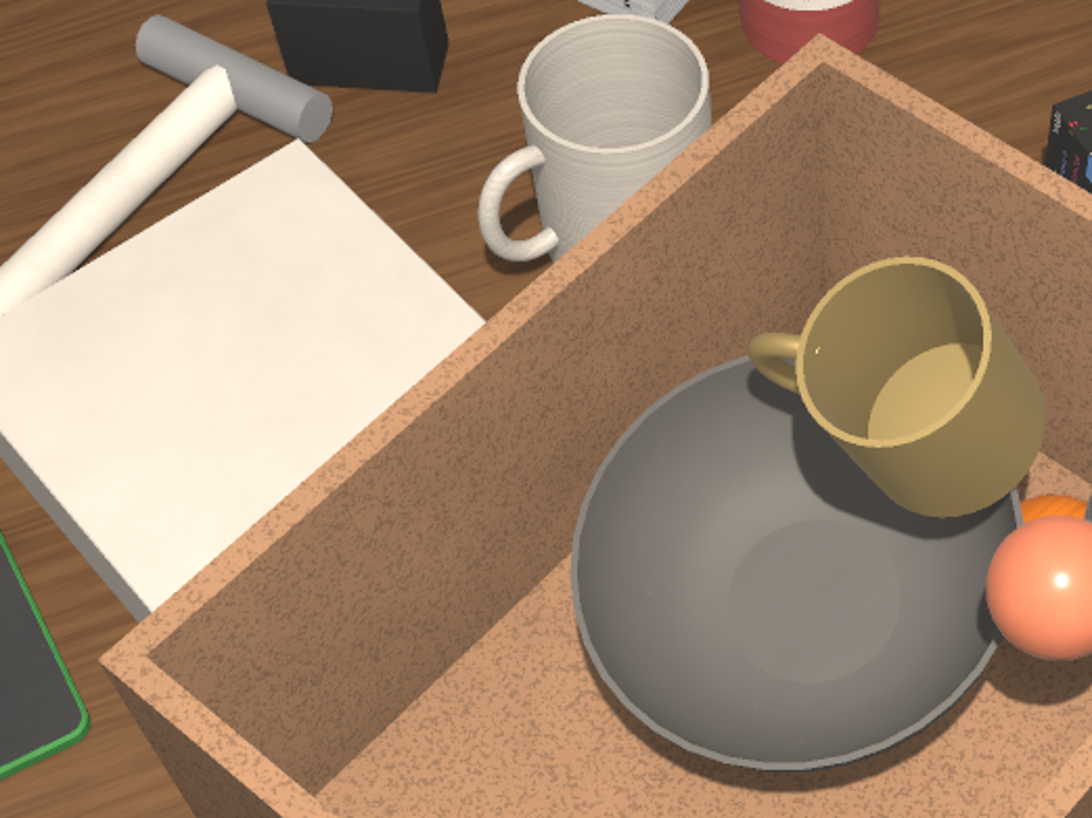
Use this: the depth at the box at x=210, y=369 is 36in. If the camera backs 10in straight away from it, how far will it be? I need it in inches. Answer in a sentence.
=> That comes to 46in.
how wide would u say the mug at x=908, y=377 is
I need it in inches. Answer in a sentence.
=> The width of the mug at x=908, y=377 is 4.3in.
